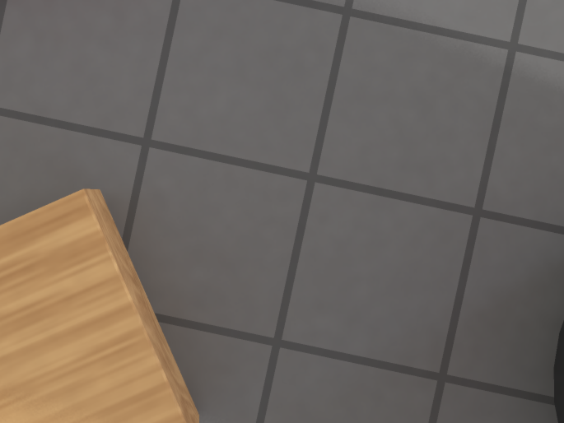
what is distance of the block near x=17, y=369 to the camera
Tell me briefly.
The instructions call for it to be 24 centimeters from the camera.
25.3 centimeters.
